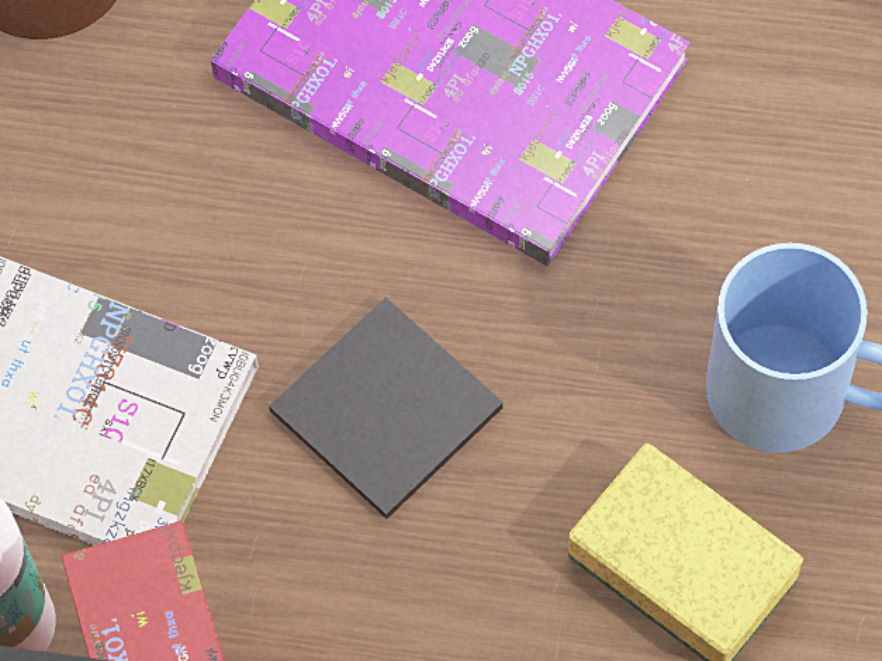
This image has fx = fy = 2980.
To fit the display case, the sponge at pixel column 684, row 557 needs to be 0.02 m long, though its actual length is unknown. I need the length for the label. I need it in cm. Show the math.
Distance ≈ 159.1 cm
Edges: (602, 494), (766, 618)
Size in the image = √((766 - 602)² + (618 - 494)²) = 206 px
Physical size = distance · size in the image / focal length = 159.1 · 206 / 2980 = 11.0 cm
